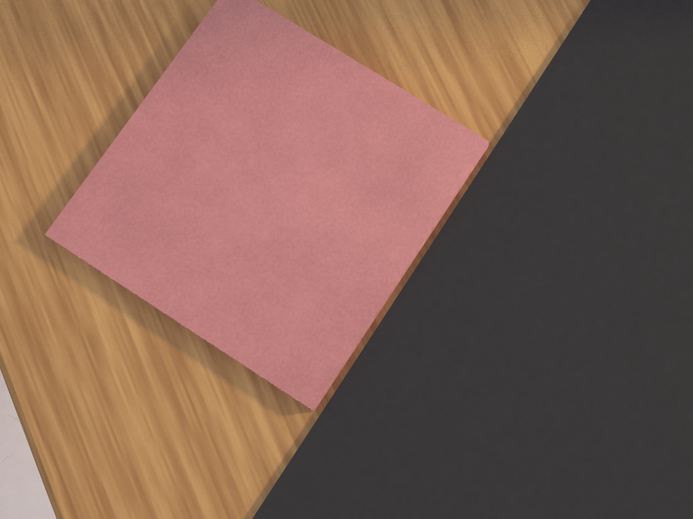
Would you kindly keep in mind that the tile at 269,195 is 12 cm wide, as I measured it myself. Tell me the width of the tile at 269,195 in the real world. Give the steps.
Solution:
Physical span = 12.0 cm, as given
Answer: 12.0 cm
